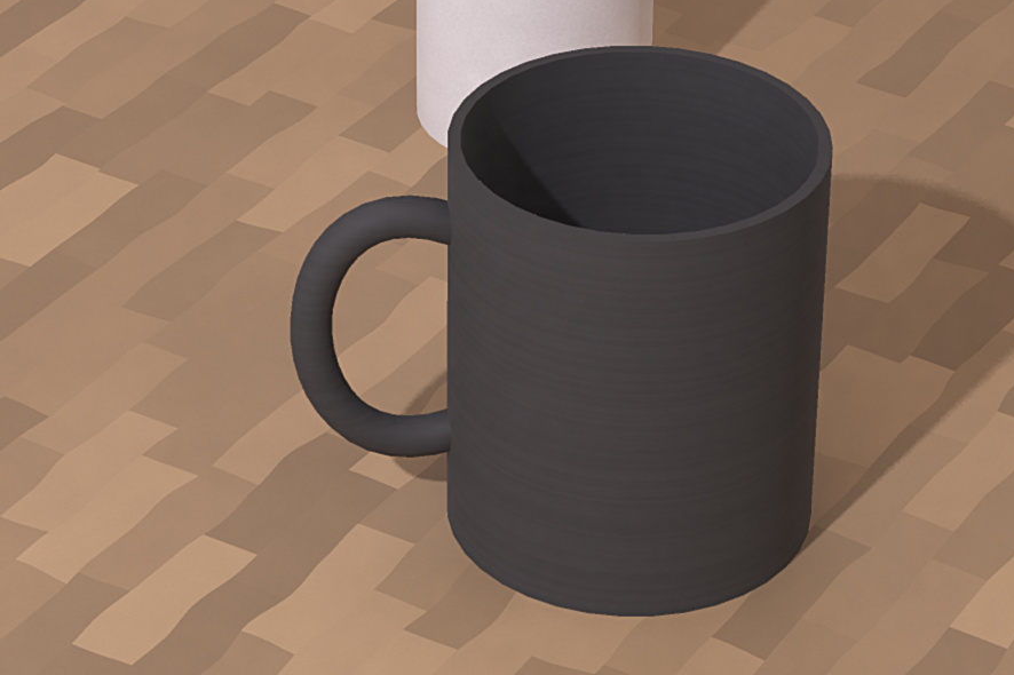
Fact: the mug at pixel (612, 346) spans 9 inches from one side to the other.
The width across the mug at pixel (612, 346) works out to 9 inches.
